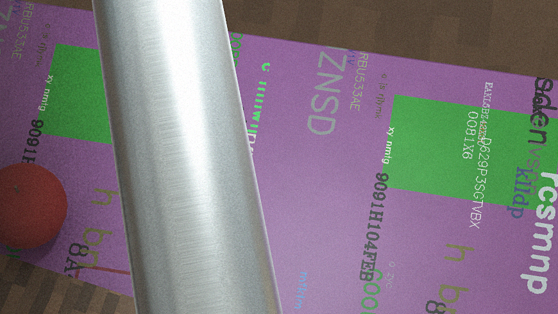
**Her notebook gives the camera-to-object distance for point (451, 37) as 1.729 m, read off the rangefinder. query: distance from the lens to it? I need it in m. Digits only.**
1.729

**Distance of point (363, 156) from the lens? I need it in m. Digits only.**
1.069

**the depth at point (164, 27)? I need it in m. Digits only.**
0.7

